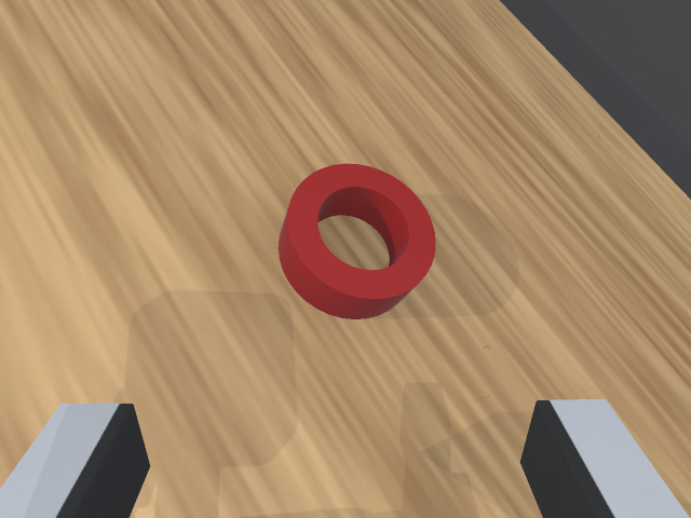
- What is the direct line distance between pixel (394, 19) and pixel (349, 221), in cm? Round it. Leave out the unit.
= 13
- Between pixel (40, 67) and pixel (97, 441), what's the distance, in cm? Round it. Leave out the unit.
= 16
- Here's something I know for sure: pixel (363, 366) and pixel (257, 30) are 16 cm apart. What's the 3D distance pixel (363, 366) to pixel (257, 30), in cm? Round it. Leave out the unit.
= 16
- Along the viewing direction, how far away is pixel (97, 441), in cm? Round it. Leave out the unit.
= 8
